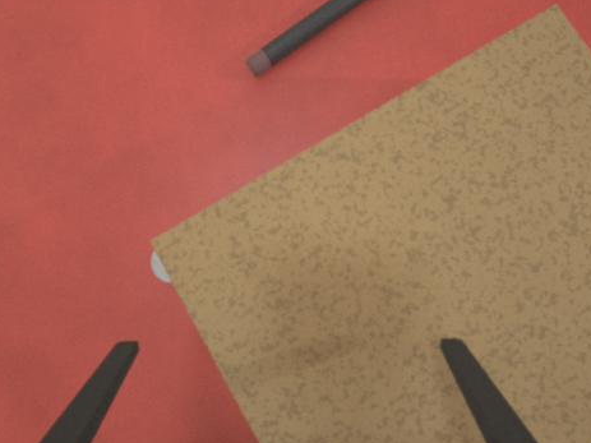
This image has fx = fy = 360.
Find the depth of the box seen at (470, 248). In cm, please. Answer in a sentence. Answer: That's 12.6 cm.
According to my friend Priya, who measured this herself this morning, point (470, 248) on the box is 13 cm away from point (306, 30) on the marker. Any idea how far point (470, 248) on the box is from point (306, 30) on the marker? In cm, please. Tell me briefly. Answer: Straight line: 13 cm.
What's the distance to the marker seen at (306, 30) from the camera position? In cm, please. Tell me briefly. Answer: Depth: 17.6 cm.
